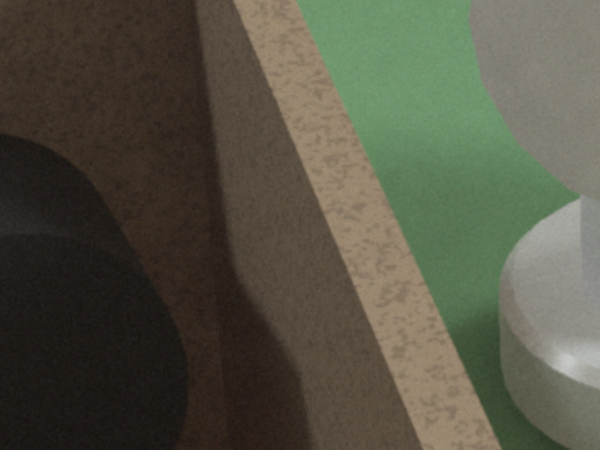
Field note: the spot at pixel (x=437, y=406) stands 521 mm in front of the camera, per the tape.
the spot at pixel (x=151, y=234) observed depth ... 752 mm
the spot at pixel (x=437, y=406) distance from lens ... 521 mm
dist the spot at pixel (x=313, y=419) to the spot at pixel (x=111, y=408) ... 43 mm
